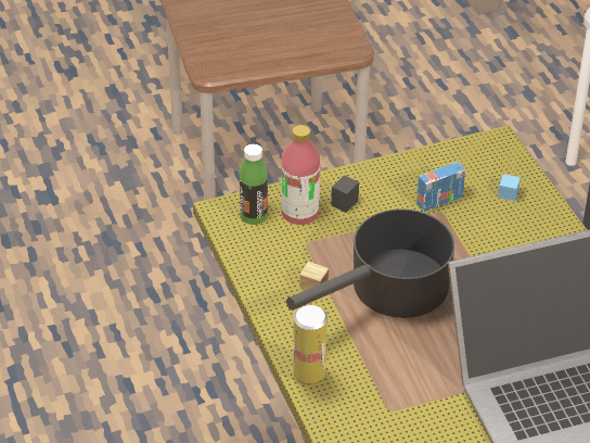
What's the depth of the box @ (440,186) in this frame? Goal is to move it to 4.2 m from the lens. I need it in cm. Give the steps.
Actual size: about 9.3 cm
Edges: (417, 195), (465, 177)
Size in pixels = sqrt((465 - 417)^2 + (195 - 177)^2) = 51 px
Focal length: about 1610 px
Distance = focal length * actual size / size in pixels = 1610 * 9.3 / 51 = 293.6 cm
